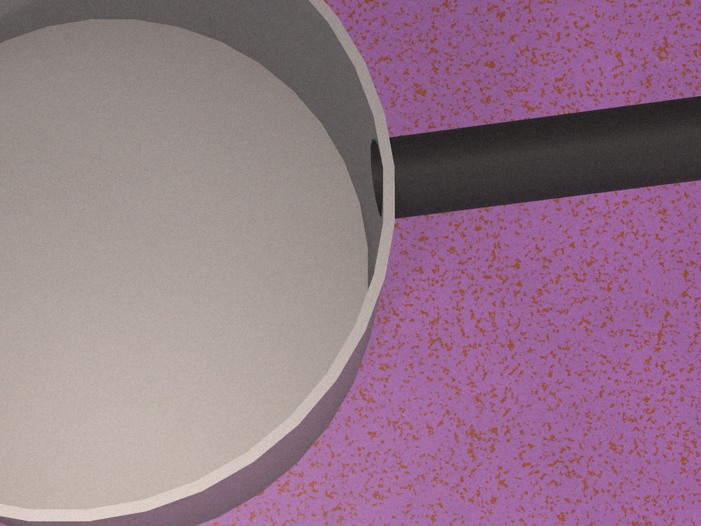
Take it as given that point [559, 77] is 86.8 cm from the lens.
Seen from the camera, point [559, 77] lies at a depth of 86.8 cm.
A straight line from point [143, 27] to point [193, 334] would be 13.4 cm long.
